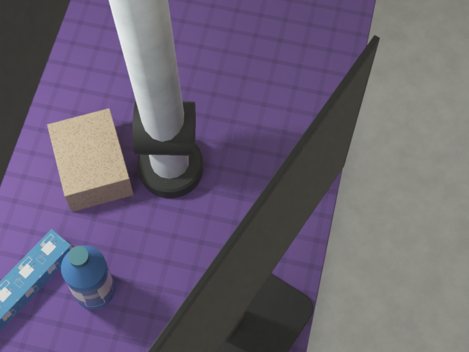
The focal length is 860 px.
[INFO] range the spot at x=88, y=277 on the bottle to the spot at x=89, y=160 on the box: 0.2 metres
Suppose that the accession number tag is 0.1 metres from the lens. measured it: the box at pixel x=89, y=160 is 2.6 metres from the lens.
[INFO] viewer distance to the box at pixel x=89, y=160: 2.6 metres
